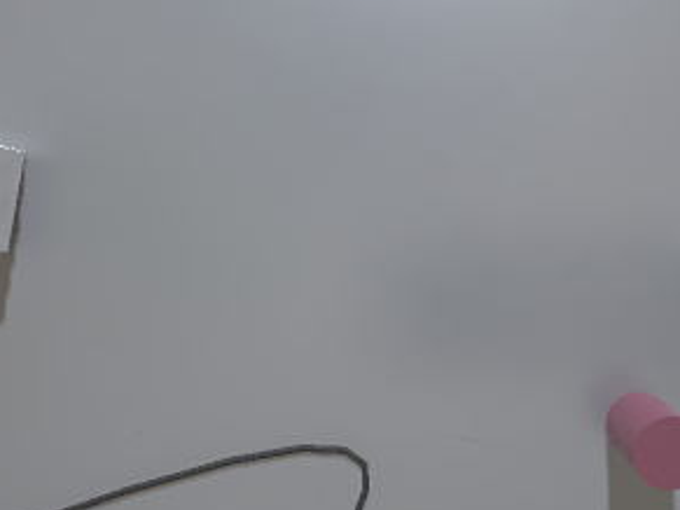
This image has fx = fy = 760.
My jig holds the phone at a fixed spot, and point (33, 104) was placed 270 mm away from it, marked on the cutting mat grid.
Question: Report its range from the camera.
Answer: The depth is 270 mm.

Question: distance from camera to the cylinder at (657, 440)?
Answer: It's 215 mm away.

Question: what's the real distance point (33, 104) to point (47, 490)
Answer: Straight line: 134 mm.

